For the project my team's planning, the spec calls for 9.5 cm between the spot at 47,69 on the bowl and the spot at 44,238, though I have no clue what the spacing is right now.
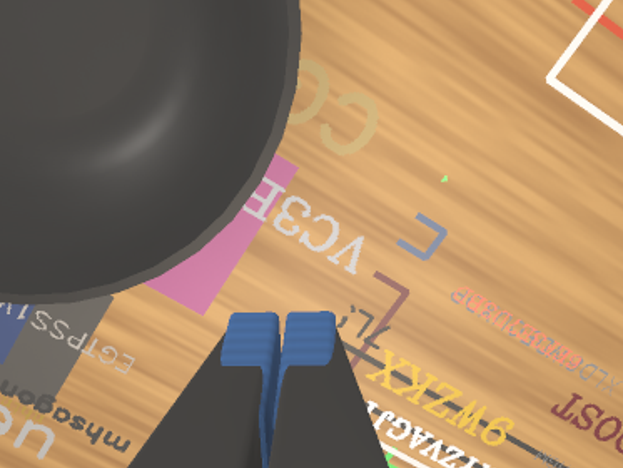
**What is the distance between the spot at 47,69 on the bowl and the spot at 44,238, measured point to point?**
~4.7 cm

